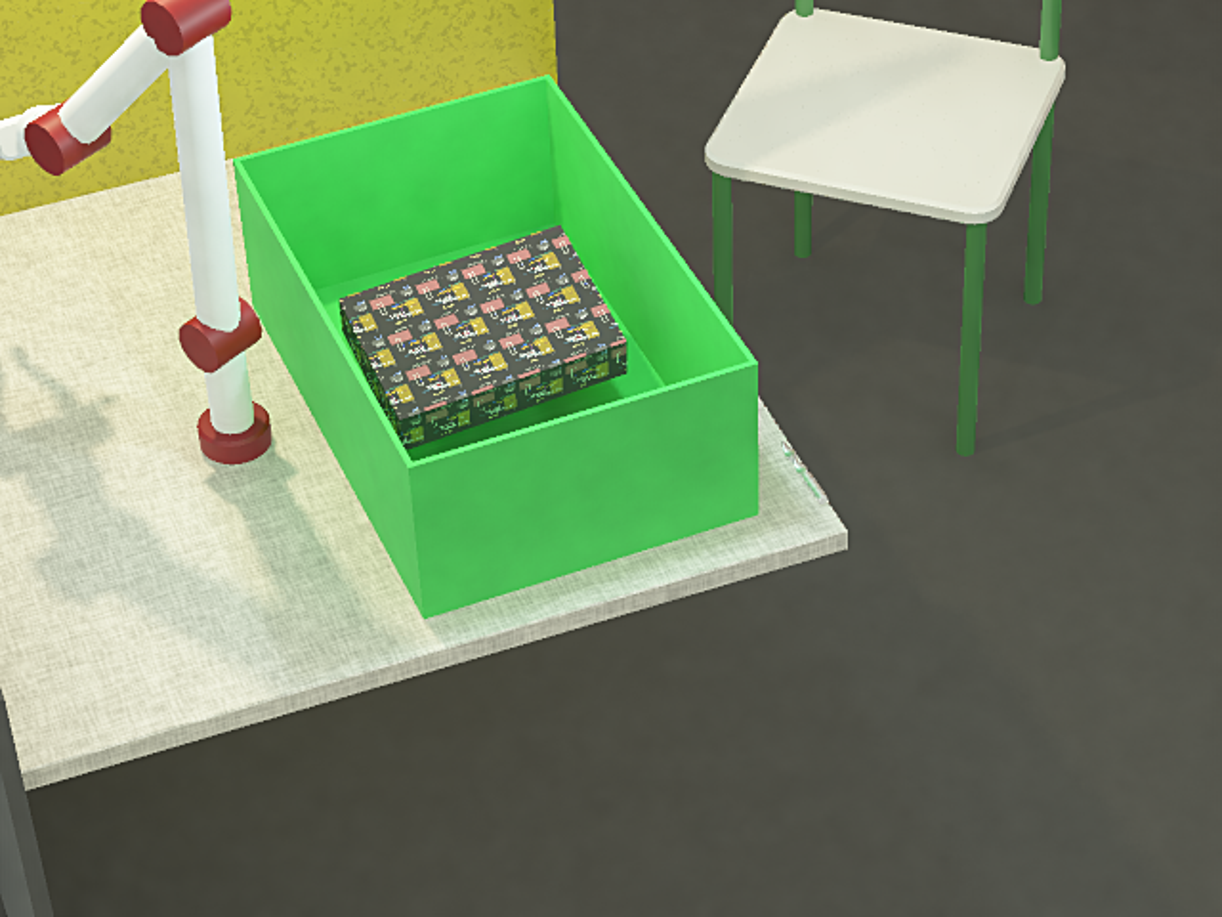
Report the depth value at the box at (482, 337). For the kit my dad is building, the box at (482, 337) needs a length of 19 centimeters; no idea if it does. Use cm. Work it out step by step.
True span ≈ 28.7 cm
Endpoints: (364, 377), (601, 295)
Span in pixels = √((601 - 364)² + (377 - 295)²) = 251 px
Focal length ≈ 3230 px
Distance = focal length × true span / span in pixels = 3230 × 28.7 / 251 = 369.3 cm
